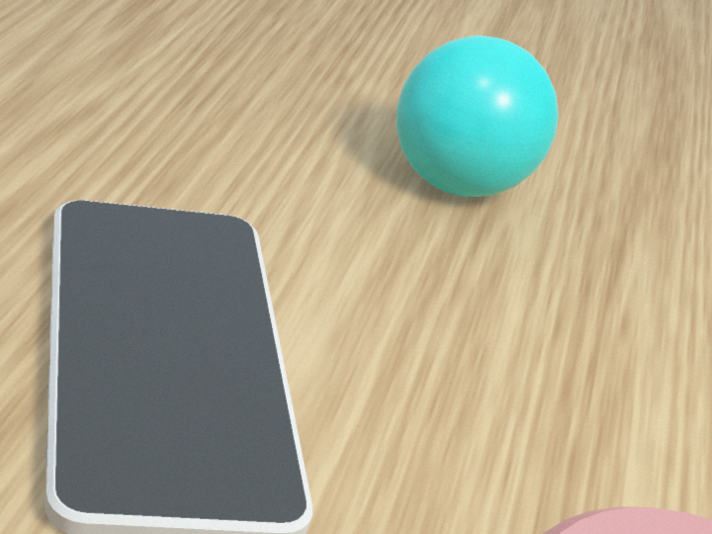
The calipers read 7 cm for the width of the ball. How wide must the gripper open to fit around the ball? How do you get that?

Physical size ~ 7.0 cm (as stated)
Answer: 7.0 cm
